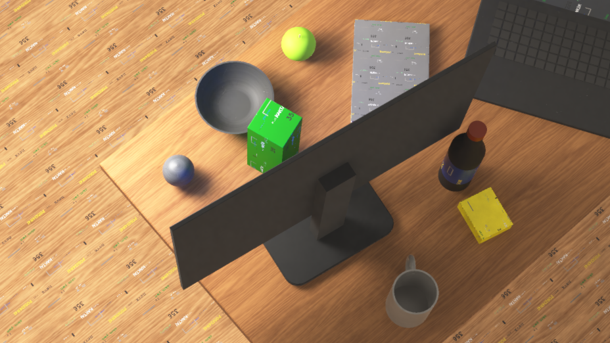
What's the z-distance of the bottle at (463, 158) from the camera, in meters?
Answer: 2.08 m
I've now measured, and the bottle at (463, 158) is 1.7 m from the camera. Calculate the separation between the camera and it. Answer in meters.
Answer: 1.7 m
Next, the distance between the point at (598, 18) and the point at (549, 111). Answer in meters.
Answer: 0.17 m
